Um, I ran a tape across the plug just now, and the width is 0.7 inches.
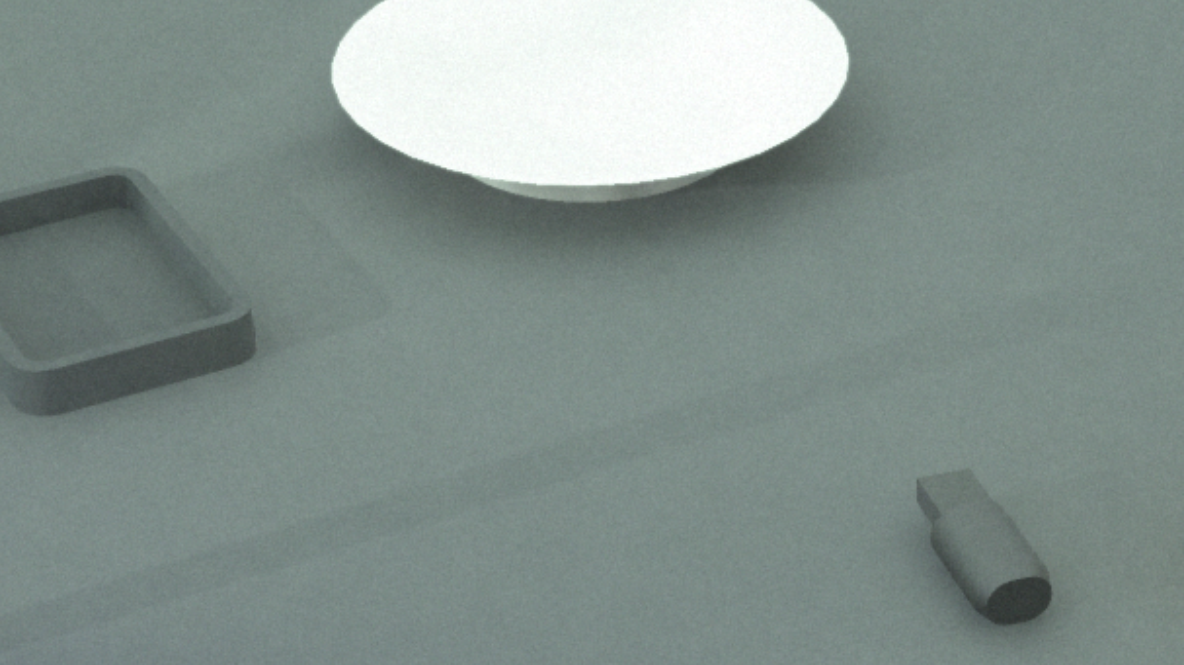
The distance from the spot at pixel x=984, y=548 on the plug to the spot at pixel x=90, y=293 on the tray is 9.6 inches.
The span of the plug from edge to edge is 0.7 inches.
